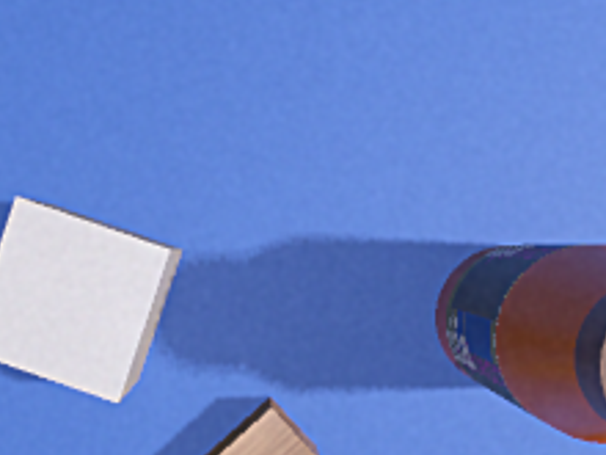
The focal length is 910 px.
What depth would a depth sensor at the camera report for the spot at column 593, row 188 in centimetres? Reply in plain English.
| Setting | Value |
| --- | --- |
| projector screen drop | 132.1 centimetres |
I'd estimate 27.5 centimetres.
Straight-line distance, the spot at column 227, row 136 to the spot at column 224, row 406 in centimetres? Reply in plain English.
Approximately 8 centimetres.
